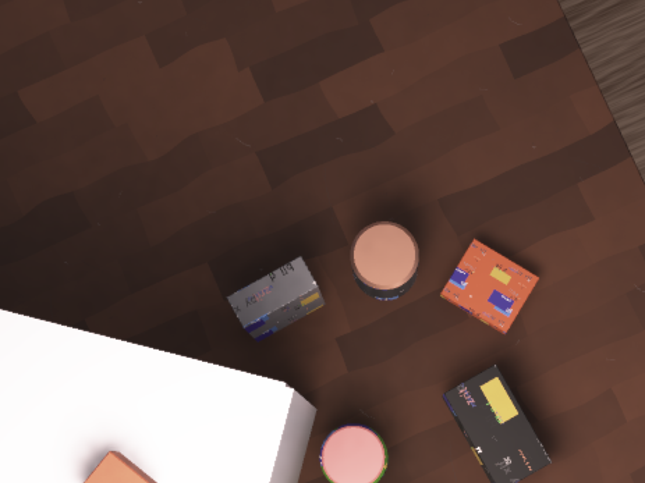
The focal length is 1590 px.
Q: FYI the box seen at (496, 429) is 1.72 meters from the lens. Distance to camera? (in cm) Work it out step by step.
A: Depth ~ 172.0 cm (given)
There's nothing to calculate: the depth is 172.0 cm.
